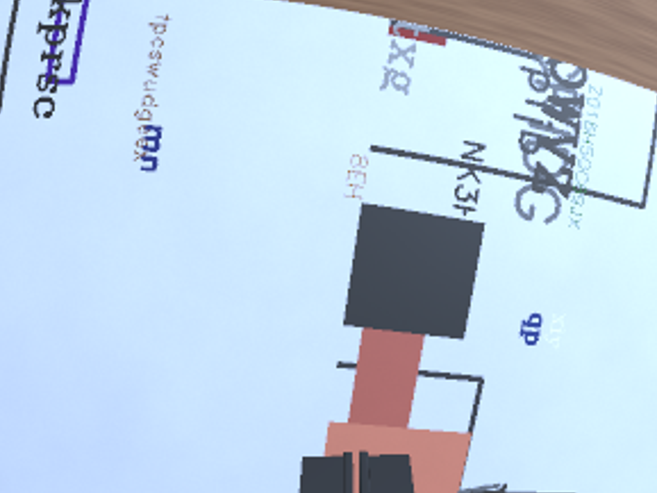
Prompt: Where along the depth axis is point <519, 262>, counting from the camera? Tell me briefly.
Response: The camera is 165 millimeters from point <519, 262>.

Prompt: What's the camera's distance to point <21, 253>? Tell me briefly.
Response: Its depth is about 151 millimeters.

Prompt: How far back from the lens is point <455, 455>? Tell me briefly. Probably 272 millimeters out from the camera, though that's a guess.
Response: That's 169 millimeters.

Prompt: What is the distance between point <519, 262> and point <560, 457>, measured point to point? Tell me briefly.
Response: I'd say 62 millimeters.

